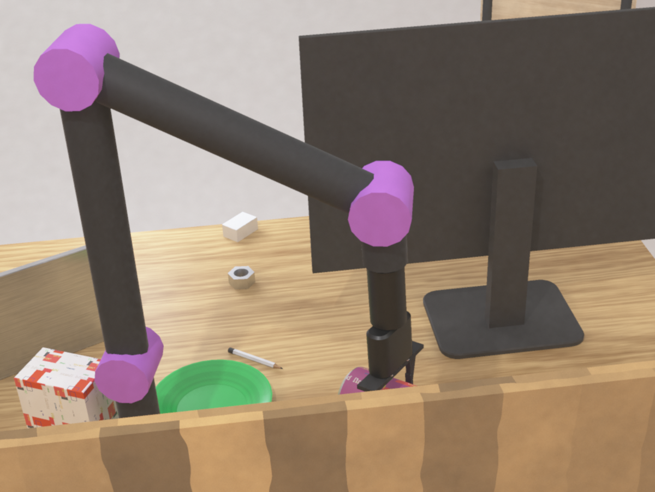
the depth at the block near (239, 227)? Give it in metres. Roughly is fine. About 1.7 m.
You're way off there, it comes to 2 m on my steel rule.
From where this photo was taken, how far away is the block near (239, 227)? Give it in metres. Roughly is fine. 2 m.
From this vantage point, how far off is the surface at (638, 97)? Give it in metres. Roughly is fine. About 1.5 m.
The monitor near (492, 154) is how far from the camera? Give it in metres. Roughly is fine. About 1.6 m.
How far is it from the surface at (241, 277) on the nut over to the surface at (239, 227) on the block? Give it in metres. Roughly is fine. About 0.2 m.
